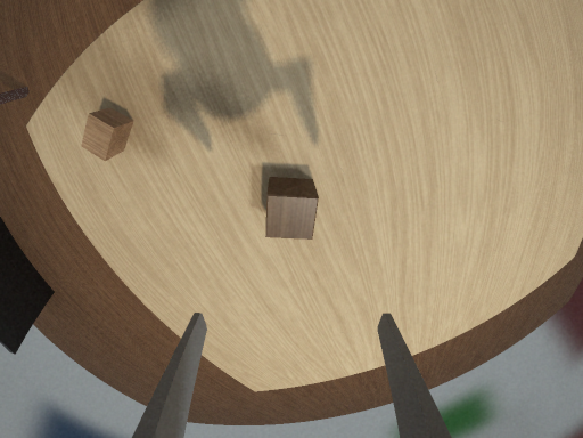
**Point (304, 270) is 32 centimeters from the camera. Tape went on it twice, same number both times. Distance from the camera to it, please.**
32 centimeters

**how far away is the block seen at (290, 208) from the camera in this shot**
~21.8 centimeters

